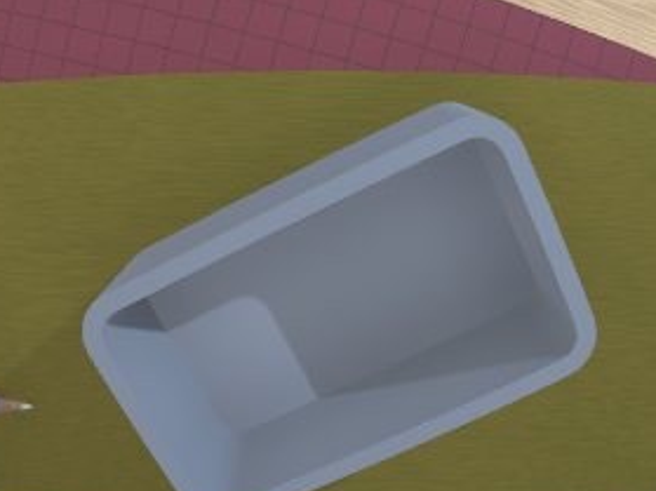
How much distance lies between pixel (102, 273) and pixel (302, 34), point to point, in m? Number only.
0.131
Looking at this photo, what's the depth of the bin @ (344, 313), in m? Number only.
0.326
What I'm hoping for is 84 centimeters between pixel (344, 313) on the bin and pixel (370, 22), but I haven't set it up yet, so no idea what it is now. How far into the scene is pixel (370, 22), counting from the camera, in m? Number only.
0.303
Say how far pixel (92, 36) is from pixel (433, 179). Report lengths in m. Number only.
0.151
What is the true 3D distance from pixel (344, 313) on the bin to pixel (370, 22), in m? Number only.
0.12
